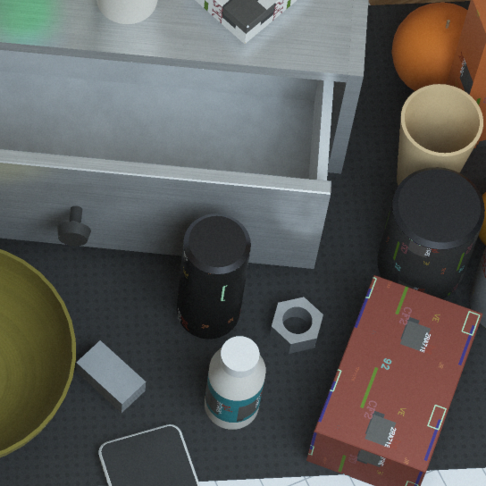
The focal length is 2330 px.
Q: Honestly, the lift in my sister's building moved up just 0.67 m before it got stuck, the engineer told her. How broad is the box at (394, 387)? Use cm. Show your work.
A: Distance ~ 184.9 cm
Opposite edges: (338, 366), (448, 407)
Size in the image = sqrt((448 - 338)**2 + (407 - 366)**2) = 117 px
Physical size = distance * size in the image / focal length = 184.9 * 117 / 2330 = 9.3 cm
